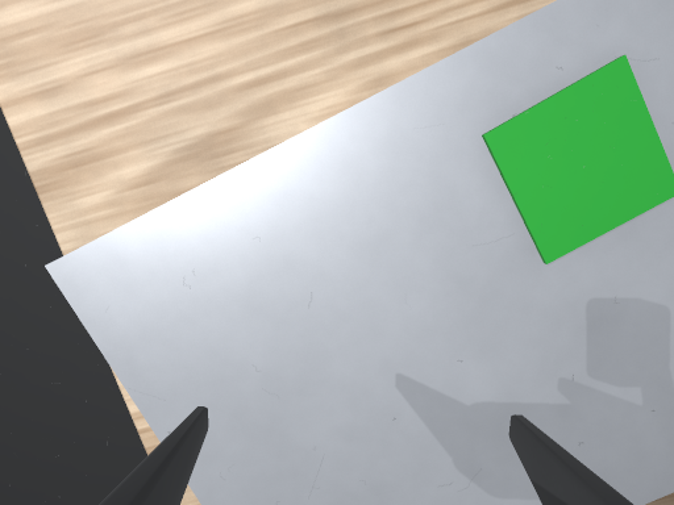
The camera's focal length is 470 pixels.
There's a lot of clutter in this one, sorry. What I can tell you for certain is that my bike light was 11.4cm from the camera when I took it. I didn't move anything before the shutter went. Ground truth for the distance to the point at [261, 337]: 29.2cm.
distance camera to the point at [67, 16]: 25.3cm
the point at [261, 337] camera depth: 29.2cm
